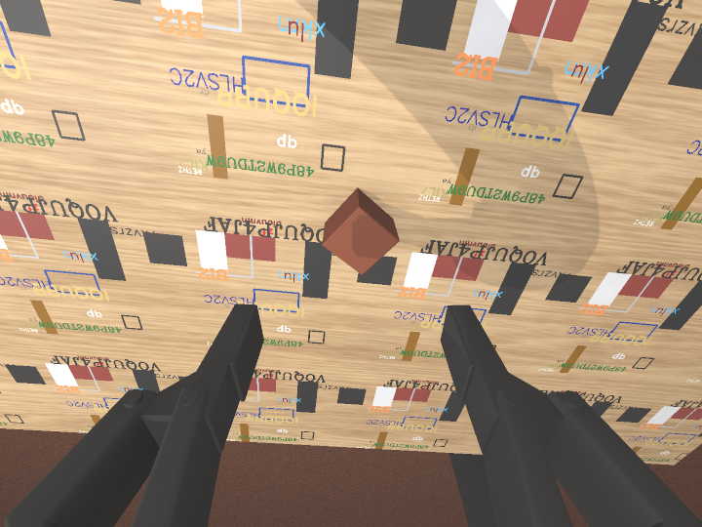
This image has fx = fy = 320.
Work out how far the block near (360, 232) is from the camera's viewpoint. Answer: 25.6 centimetres
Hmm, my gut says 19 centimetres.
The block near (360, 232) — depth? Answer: 25.6 centimetres
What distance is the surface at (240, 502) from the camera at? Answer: 231 centimetres
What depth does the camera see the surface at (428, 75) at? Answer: 23.7 centimetres
